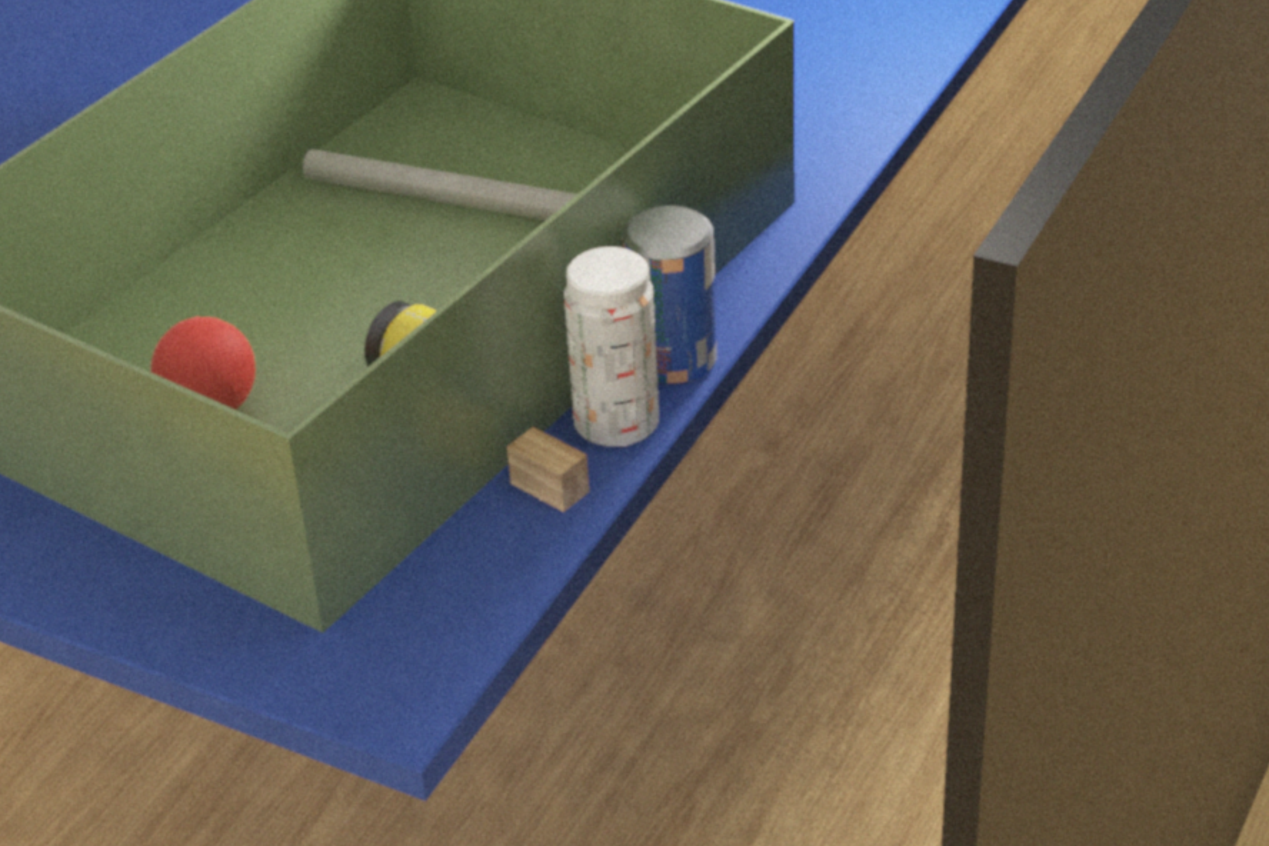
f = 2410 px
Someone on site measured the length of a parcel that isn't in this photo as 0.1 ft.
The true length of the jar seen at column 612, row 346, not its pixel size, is 0.5 ft.
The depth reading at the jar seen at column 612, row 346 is 5.6 ft.
